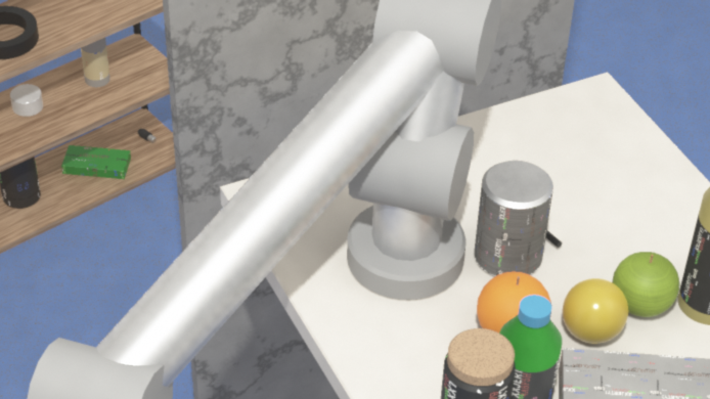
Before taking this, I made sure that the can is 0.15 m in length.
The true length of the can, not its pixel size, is 0.15 m.
